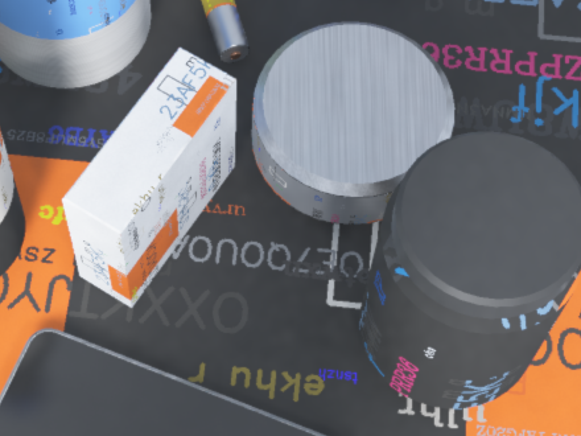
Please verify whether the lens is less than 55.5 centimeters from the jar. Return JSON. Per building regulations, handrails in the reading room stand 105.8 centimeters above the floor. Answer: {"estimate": true}
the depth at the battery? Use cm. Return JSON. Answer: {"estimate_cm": 63.4}
